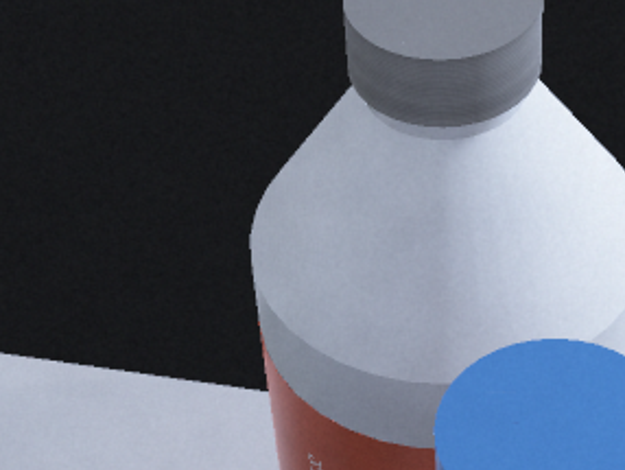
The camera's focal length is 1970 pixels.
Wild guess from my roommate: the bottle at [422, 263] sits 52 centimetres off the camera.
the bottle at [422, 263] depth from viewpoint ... 30 centimetres
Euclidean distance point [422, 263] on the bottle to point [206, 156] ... 62 centimetres
